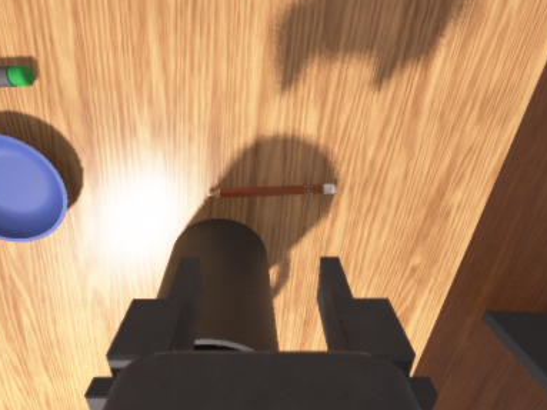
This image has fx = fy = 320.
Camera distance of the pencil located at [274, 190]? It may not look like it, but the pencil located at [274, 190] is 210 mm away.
210 mm.
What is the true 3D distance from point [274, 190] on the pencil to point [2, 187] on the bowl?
Roughly 175 mm.
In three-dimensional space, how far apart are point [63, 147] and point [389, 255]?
Roughly 240 mm.
